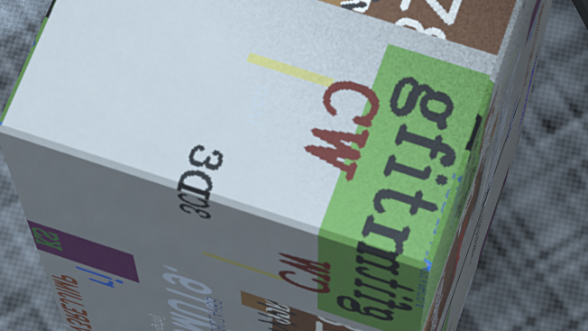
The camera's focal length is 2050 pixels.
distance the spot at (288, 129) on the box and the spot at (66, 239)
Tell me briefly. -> approx 0.052m
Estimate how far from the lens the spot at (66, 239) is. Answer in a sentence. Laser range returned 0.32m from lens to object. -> I'll go with the given 0.32m.
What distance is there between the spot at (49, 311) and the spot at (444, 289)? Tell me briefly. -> Straight line: 0.133m.
